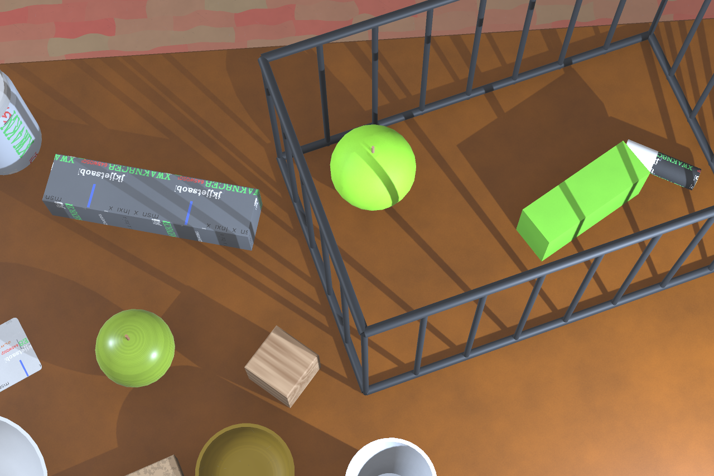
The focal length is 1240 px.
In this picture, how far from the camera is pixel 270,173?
113.2 centimeters.
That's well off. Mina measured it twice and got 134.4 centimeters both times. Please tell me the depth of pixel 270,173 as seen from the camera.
134.4 centimeters.
